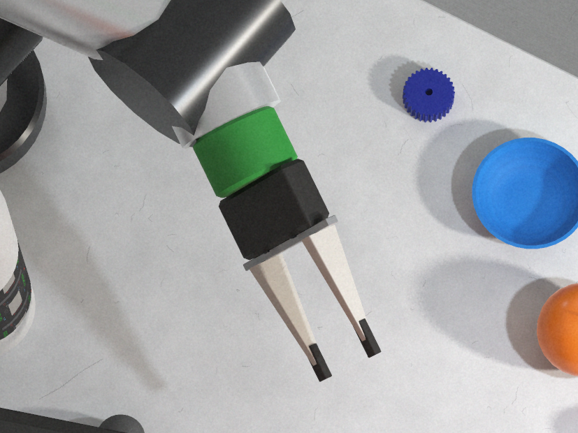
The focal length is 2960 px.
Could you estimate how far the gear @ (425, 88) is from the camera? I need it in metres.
2.44 m.
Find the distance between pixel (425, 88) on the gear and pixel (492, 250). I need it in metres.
0.15 m.
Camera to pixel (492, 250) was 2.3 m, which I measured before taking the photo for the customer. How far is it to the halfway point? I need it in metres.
1.15 m.
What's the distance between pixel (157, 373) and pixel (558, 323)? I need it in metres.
0.31 m.
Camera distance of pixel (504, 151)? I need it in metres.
2.3 m.
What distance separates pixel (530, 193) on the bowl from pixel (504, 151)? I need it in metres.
0.04 m.
